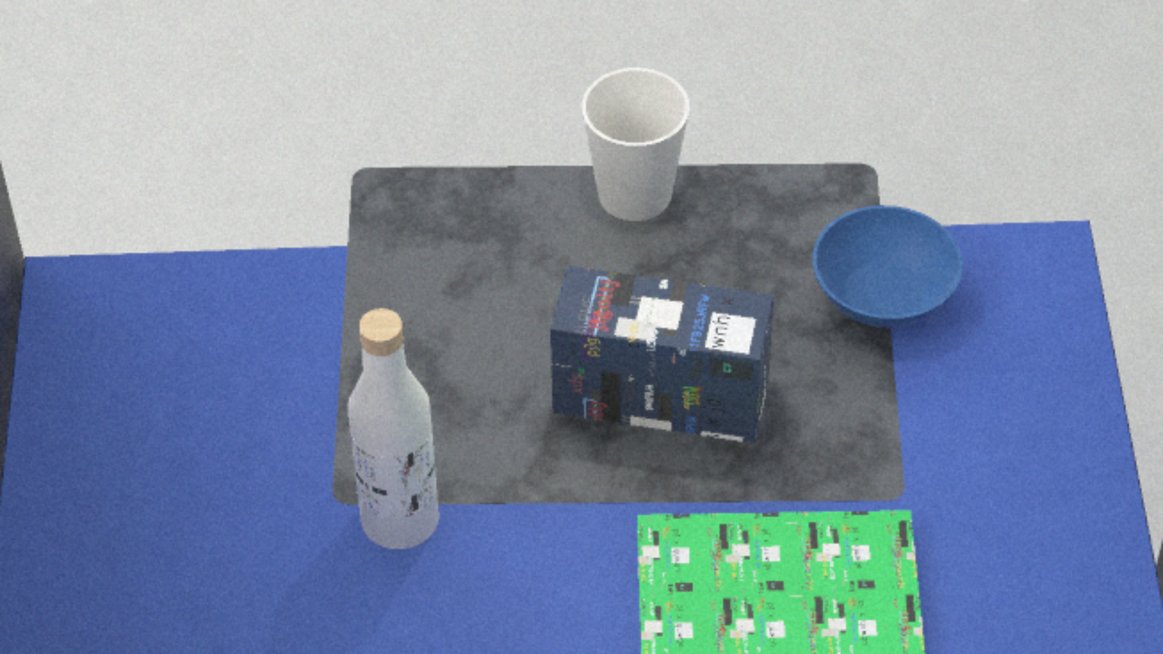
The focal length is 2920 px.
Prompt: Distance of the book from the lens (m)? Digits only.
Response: 2.18

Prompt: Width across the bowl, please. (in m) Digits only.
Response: 0.12

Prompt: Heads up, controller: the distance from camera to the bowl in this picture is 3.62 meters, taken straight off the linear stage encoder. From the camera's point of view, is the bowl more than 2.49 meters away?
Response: yes

